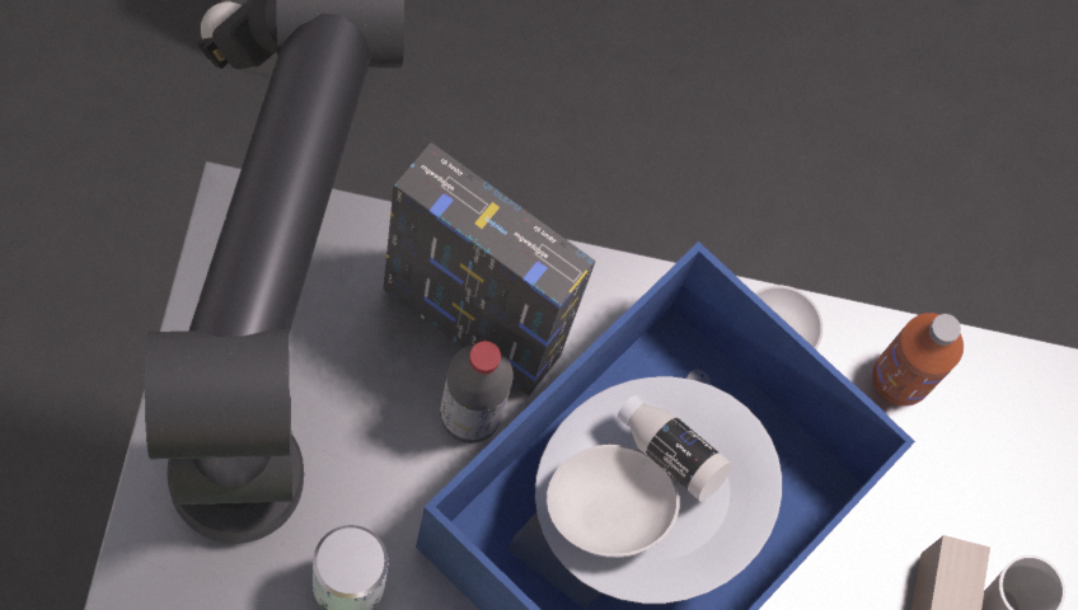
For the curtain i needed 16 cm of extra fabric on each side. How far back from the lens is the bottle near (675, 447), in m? 1.98 meters
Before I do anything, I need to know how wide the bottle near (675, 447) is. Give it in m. 0.05 meters
